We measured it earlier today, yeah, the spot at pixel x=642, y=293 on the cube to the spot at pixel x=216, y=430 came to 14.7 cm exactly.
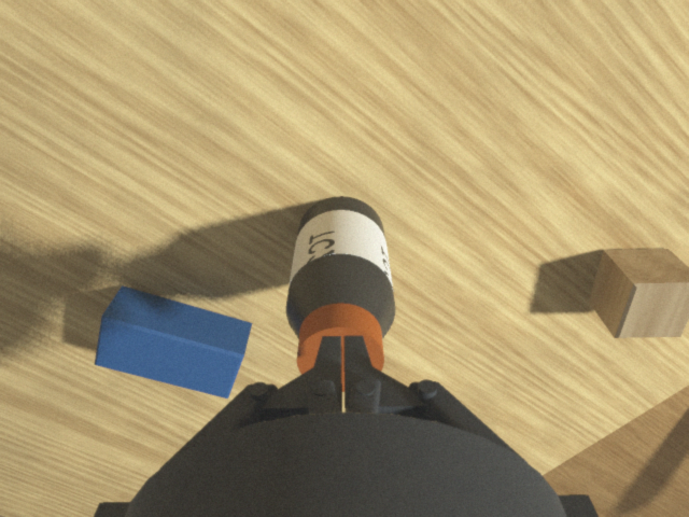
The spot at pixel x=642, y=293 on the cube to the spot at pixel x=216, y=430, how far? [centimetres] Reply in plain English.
14.7 cm, as you mentioned.
